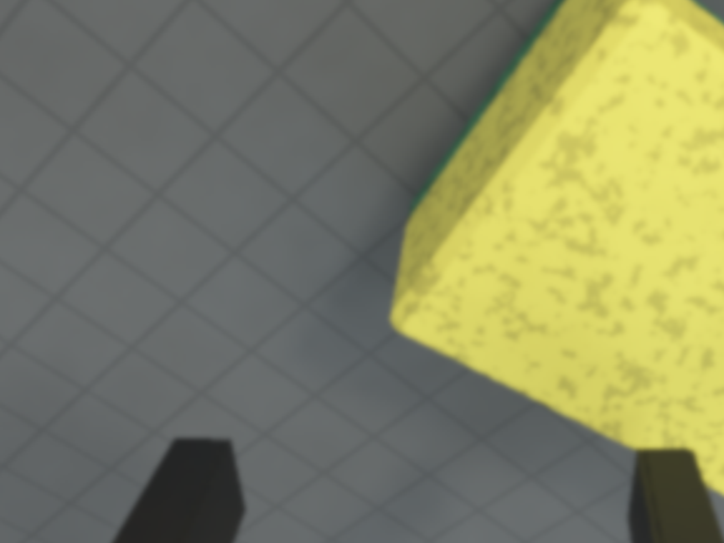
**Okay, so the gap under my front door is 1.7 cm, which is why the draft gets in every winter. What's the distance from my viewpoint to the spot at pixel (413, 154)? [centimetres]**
14.8 cm

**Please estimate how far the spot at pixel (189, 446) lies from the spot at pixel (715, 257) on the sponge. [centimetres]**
8.1 cm

